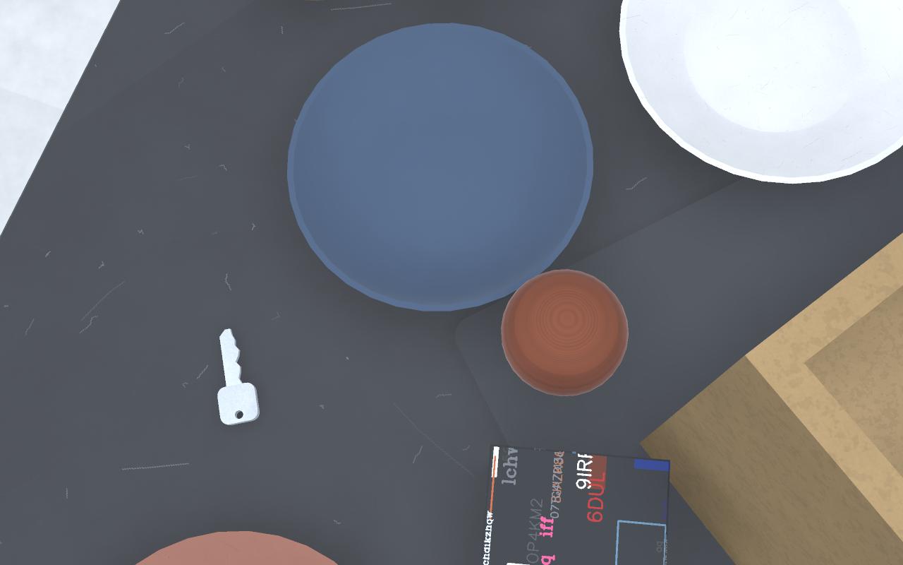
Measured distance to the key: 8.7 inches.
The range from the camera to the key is 8.7 inches.
